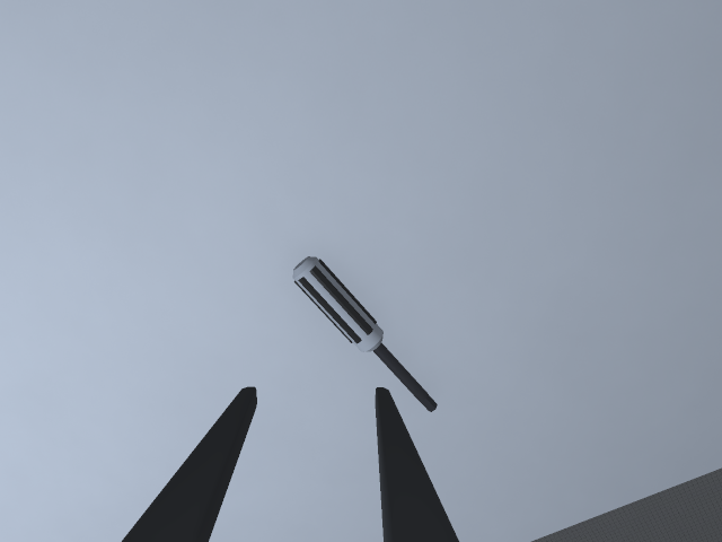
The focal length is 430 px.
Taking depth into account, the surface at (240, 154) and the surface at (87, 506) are 27 cm apart.
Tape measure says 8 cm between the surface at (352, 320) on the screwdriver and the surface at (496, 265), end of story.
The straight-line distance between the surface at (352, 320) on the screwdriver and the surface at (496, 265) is 8 cm.
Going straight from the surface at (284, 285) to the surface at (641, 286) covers 19 cm.
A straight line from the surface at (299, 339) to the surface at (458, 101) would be 15 cm long.
